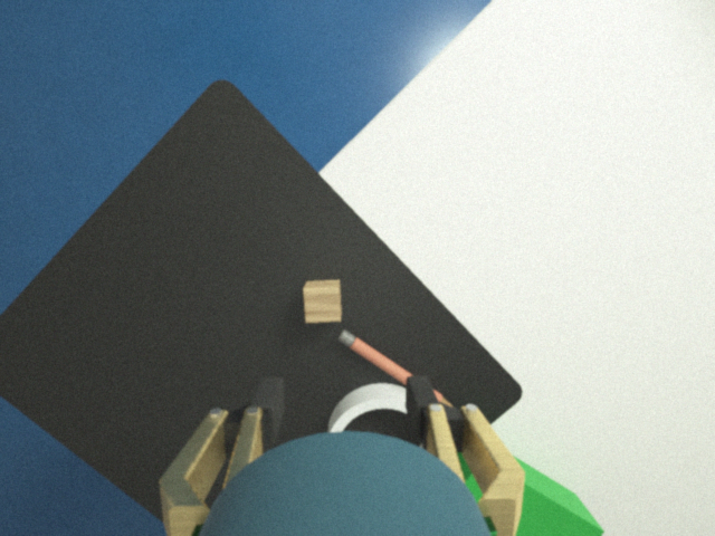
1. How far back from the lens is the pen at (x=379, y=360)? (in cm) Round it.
about 30 cm
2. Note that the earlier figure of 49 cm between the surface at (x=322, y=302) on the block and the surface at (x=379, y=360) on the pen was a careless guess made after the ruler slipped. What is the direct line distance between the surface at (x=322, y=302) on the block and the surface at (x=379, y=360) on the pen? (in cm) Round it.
about 7 cm
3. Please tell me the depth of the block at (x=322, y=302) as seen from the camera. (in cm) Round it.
about 27 cm
